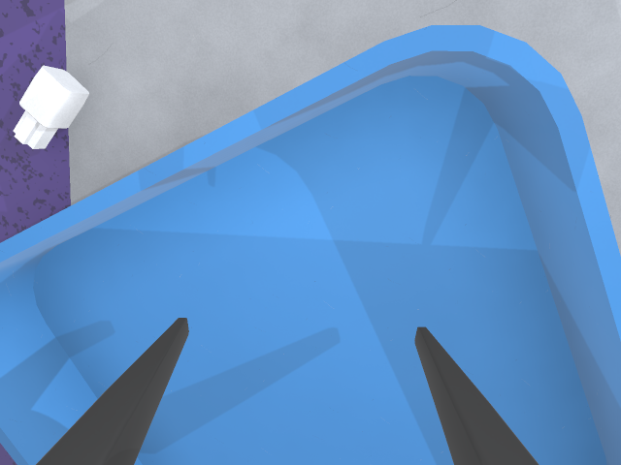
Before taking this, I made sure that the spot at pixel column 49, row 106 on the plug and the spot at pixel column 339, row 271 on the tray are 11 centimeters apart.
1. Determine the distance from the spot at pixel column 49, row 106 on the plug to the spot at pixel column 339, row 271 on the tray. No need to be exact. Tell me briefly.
11 centimeters, going by the figure you gave.
